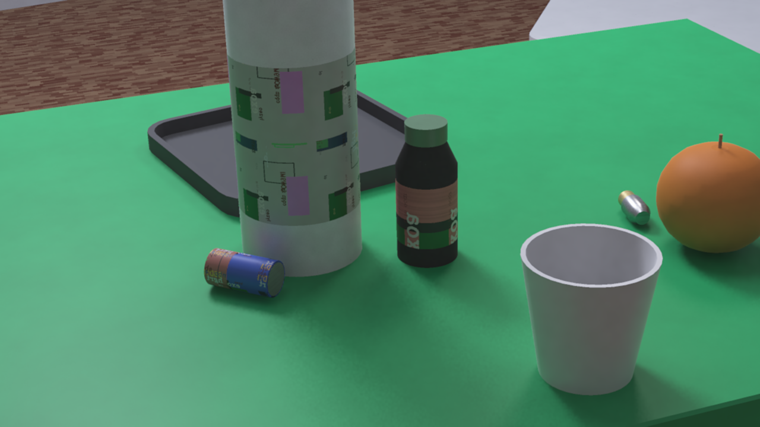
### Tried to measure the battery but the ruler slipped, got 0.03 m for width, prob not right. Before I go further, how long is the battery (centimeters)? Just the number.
5.5

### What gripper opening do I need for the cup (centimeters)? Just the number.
7.1

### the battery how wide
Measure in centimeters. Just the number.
2.5

